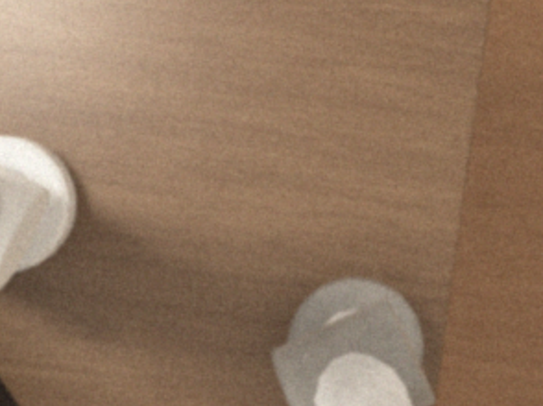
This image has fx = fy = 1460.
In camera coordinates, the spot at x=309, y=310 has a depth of 111 cm.
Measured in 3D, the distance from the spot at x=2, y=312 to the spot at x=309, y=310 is 24.4 cm.
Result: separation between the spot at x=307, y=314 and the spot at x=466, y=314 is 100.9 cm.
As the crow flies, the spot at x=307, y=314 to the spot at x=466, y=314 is 100.9 cm.
